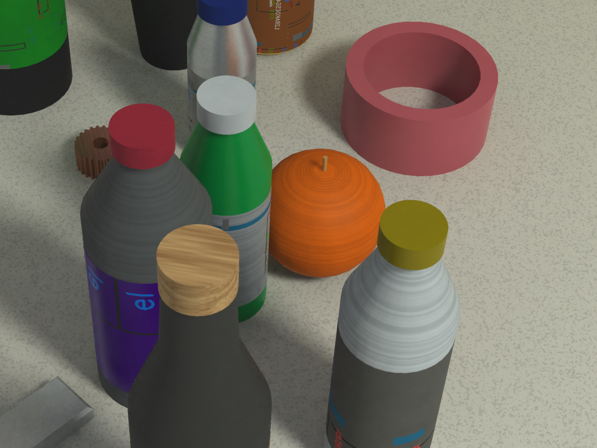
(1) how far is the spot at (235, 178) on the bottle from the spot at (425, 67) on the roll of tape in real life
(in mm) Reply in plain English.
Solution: Going straight from the spot at (425, 67) on the roll of tape to the spot at (235, 178) on the bottle covers 262 mm.
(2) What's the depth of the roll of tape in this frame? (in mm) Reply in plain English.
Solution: The roll of tape sits 868 mm from the camera.
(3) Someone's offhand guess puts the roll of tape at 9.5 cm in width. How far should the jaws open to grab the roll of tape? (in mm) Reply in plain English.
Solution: Edge to edge, the roll of tape spans 96 mm.
